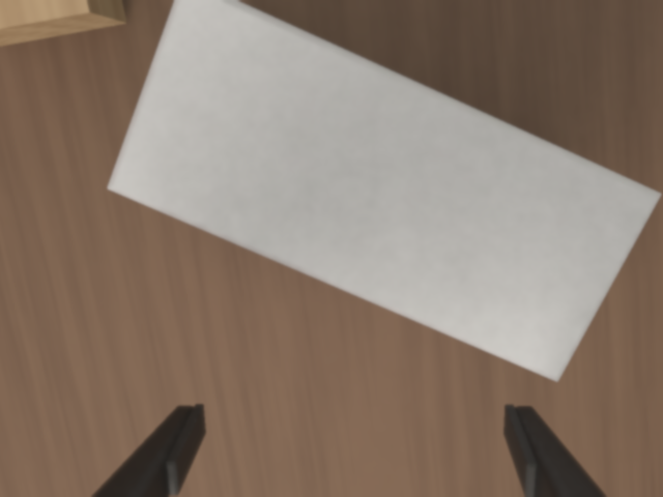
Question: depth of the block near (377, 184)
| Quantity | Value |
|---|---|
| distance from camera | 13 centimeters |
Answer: The block near (377, 184) is at a depth of 13 centimeters.

